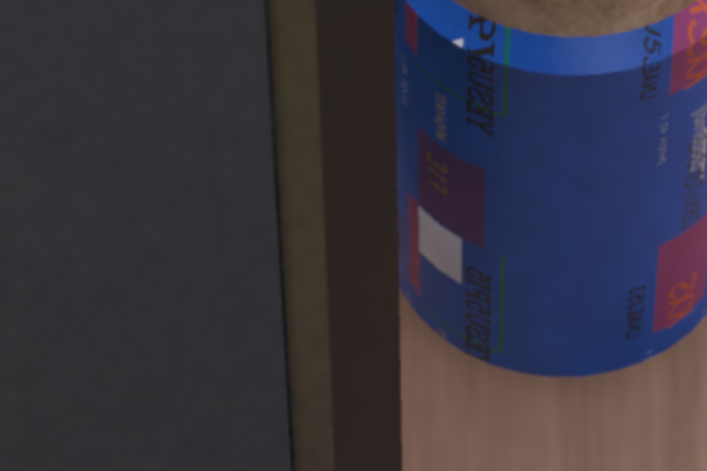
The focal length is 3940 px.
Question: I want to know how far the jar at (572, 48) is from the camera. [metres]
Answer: 0.675 m

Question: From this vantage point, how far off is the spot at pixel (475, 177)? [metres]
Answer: 0.706 m

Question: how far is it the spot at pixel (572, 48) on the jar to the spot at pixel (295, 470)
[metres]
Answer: 0.266 m

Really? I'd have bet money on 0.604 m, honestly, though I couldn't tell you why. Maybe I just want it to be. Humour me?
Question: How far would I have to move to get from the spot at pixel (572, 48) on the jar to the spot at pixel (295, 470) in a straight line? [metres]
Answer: 0.266 m

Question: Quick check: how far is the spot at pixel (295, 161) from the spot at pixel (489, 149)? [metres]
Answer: 0.328 m

